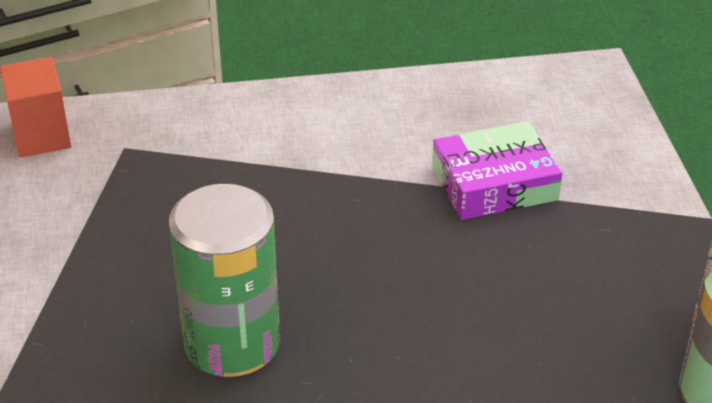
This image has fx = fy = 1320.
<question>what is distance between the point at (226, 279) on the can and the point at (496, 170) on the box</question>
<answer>Close to 27.5 centimetres.</answer>
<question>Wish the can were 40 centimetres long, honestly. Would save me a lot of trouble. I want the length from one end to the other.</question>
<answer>I make the can about 13.2 centimetres.</answer>
